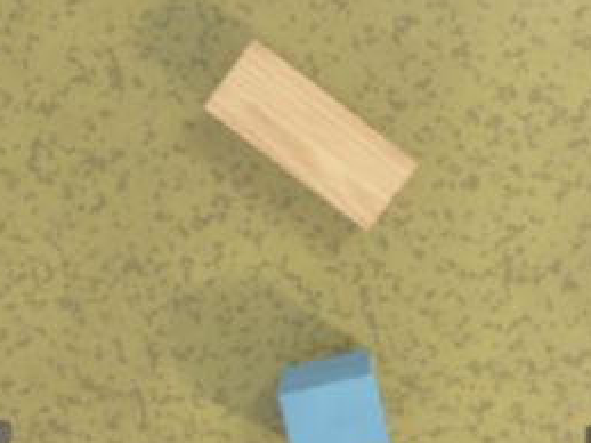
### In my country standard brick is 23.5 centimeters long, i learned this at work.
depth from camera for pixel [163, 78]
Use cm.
~42.1 centimeters

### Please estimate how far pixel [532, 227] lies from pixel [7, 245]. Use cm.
~22.8 centimeters

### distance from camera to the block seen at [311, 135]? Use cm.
~39.7 centimeters

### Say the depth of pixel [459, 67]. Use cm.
~41.4 centimeters

